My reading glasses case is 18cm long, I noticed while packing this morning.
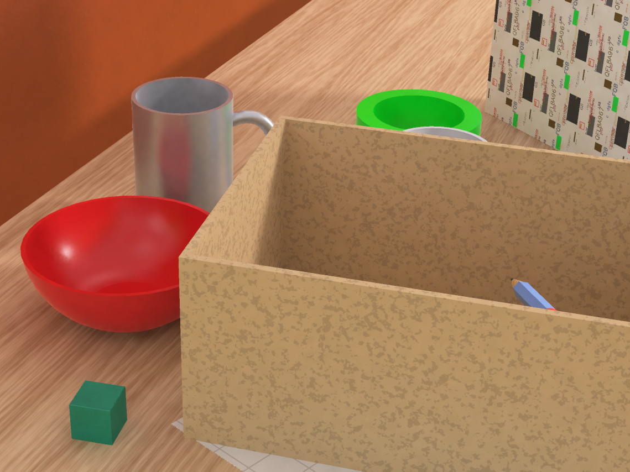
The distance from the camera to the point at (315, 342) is 65cm.
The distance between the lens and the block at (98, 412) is 69cm.
